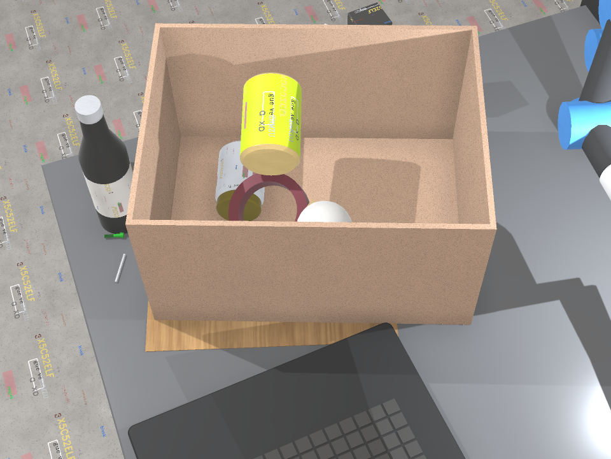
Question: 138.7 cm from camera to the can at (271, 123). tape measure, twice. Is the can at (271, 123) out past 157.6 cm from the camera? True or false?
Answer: false

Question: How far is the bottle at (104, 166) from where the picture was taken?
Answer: 140.2 cm

